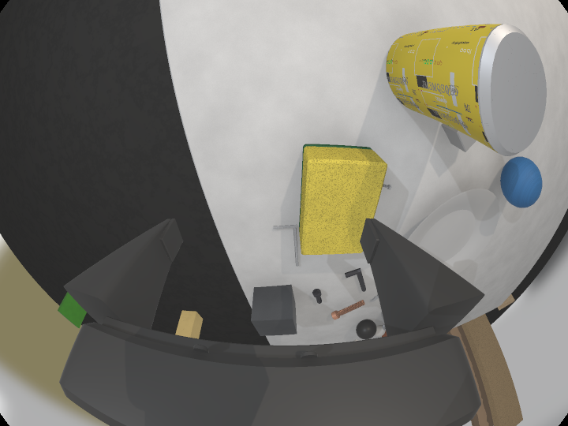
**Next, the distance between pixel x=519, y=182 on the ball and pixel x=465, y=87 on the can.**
8.4 in.

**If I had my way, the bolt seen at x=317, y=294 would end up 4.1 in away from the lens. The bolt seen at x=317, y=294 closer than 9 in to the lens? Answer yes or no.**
No.

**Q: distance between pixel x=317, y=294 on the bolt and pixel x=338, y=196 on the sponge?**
7.2 in.

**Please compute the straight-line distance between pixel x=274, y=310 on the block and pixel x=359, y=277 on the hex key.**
5 in.

